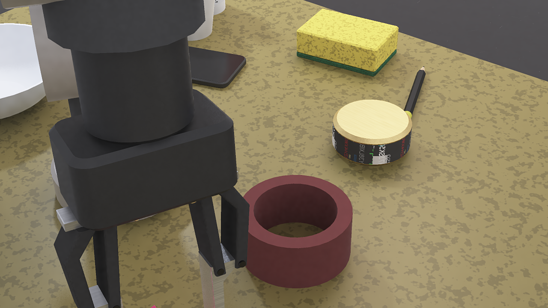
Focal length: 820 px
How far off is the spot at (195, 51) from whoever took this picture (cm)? Maybe 106.5 centimetres.
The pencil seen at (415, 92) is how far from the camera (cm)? It's roughly 97.2 centimetres from the lens.
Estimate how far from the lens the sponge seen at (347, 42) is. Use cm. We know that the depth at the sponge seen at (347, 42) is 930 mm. Depth: 93 centimetres.
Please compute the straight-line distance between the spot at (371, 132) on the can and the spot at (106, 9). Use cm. 47.3 centimetres
